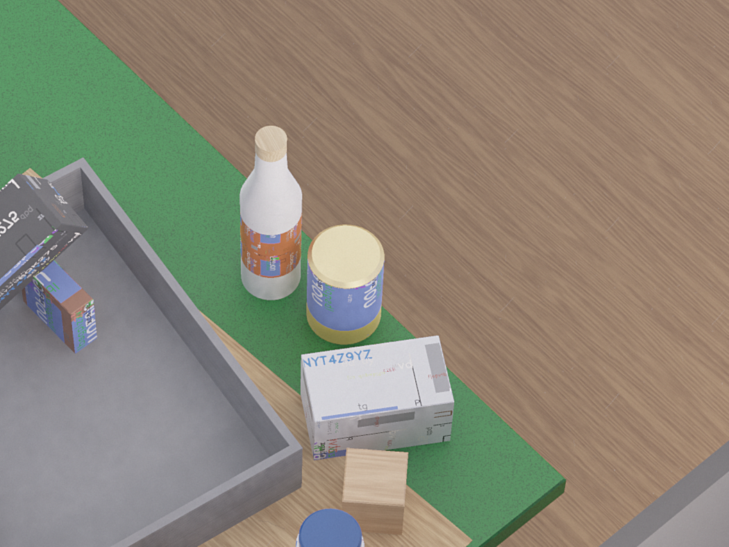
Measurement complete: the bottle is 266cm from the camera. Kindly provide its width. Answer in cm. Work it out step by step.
Depth = 266.0 cm (given)
Edge pixels: (240, 213), (301, 213)
Size in pixels = 301 − 240 = 61 px
Focal length ≈ 2760 px
Physical size = depth × size in pixels / focal length = 266.0 × 61 / 2760 = 5.9 cm
